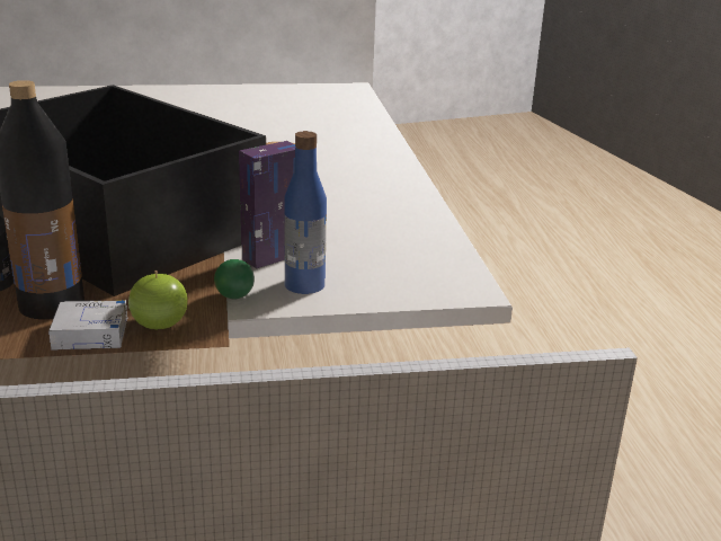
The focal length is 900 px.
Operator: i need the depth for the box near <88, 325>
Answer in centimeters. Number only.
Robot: 115.1
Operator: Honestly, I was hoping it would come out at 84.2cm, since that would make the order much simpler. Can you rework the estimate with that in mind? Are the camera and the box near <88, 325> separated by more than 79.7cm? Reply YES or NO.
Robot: YES
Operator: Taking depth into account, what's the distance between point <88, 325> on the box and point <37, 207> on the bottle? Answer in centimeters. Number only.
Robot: 16.2
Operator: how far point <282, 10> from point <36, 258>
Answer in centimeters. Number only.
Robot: 125.4
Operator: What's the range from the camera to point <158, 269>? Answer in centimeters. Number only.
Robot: 132.7
